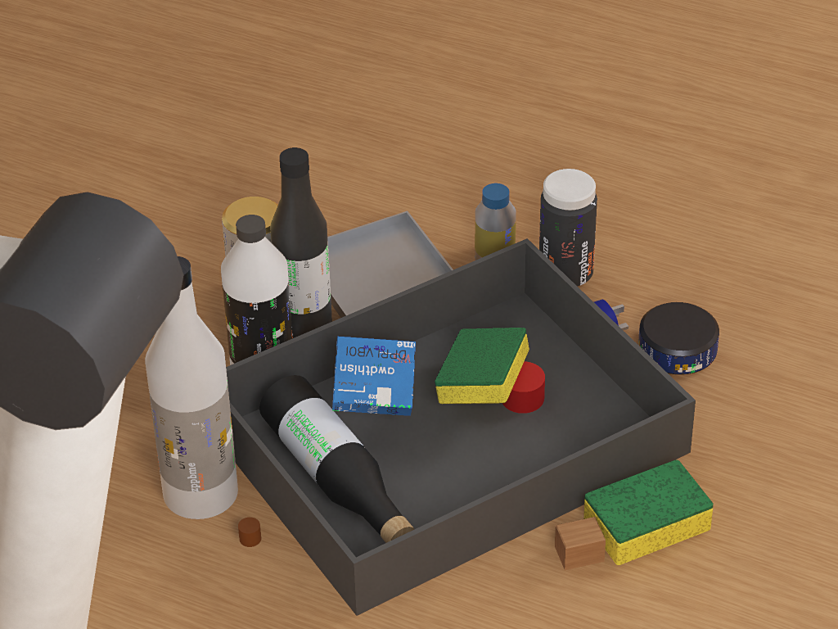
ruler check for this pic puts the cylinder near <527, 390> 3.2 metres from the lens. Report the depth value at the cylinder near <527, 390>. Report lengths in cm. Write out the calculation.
Distance ≈ 320.0 cm (from the question)
Answer: 320.0 cm
